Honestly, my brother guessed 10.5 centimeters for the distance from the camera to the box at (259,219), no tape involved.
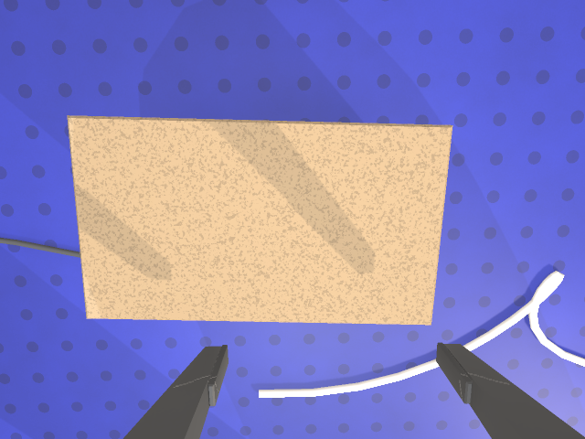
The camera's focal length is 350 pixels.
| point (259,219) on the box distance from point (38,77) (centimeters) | 17.3 |
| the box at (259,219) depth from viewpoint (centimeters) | 11.1 |
